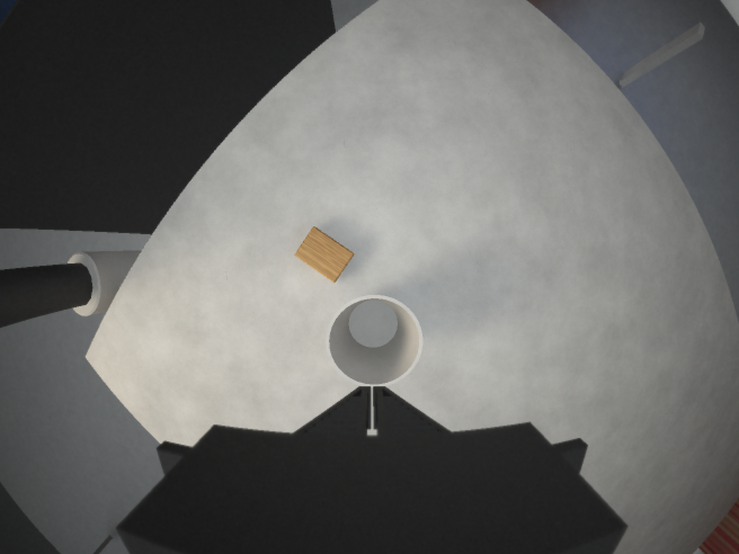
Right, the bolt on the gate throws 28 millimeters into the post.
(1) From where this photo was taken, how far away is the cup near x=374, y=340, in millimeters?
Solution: 341
